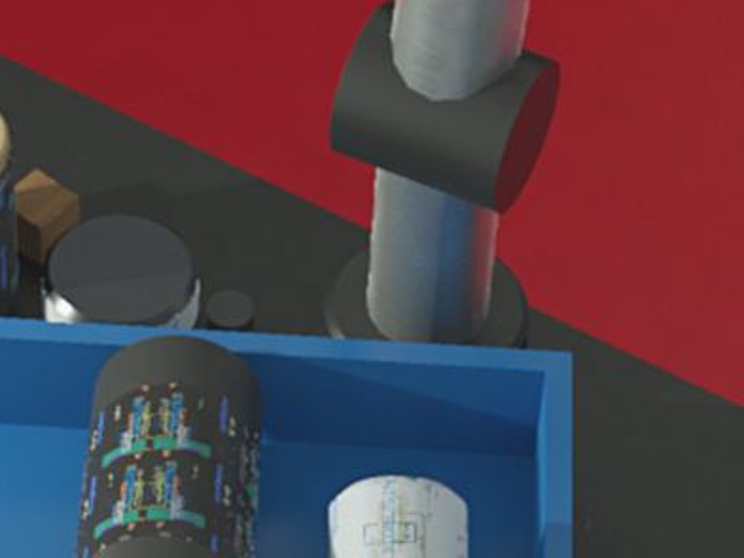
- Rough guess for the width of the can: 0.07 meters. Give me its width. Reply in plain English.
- roughly 0.08 meters
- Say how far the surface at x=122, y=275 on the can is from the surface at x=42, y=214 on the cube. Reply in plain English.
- ~0.06 meters
